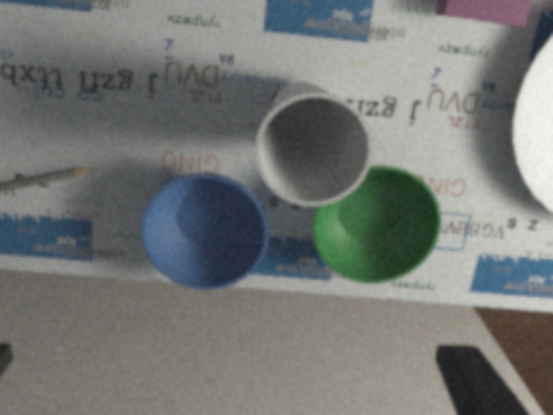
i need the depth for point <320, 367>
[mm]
930 mm
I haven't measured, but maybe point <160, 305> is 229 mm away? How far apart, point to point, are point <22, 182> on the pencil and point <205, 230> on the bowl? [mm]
163 mm
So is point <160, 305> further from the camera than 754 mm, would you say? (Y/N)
Y
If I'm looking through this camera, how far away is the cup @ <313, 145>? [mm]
435 mm
